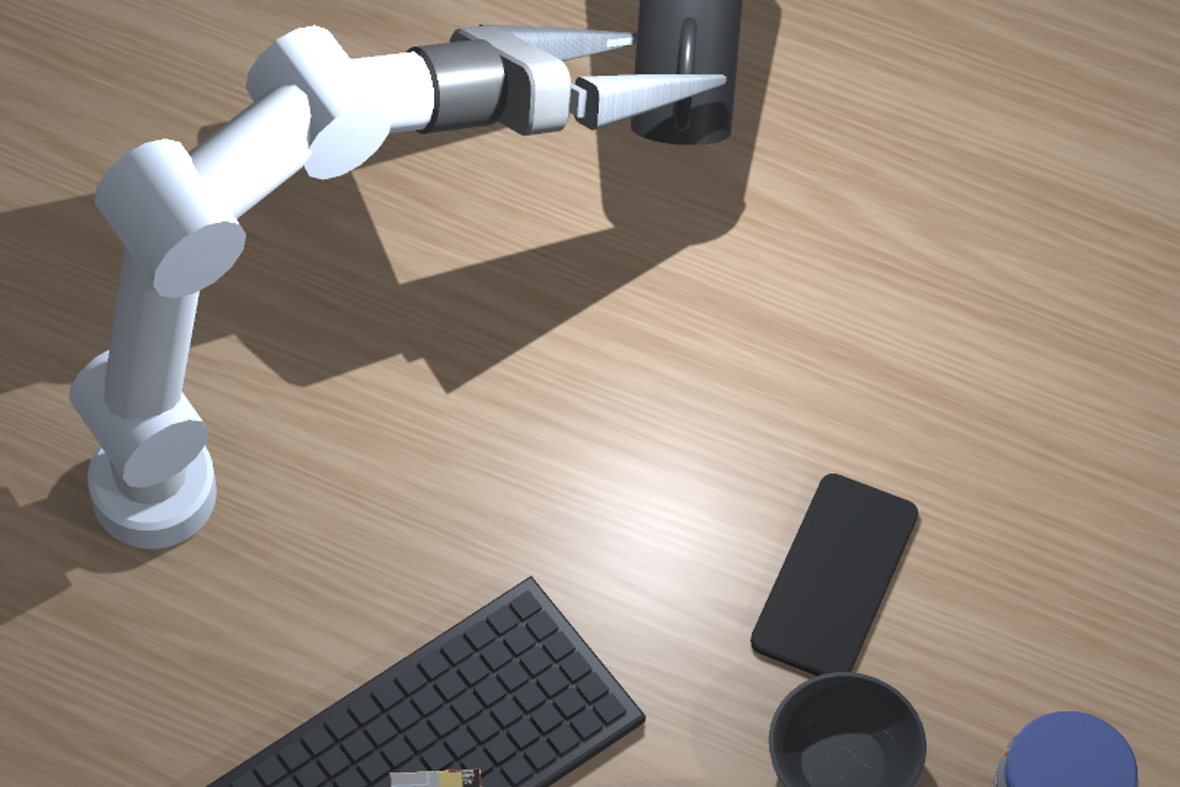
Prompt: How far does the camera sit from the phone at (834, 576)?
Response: 227 cm

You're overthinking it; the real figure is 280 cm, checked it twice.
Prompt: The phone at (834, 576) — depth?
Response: 280 cm

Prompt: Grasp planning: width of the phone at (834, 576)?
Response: 9 cm

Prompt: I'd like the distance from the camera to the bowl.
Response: 274 cm

